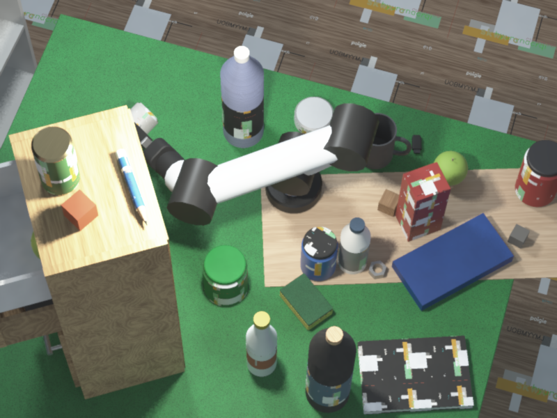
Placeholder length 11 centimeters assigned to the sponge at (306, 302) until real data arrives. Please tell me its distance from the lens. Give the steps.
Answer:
True size ≈ 10.2 cm
Endpoints: (290, 282), (321, 320)
Size in pixels = sqrt((321 - 290)^2 + (320 - 282)^2) = 49 px
Focal length ≈ 1470 px
Distance from the camera = focal length * true size / size in pixels = 1470 * 10.2 / 49 = 306.0 cm
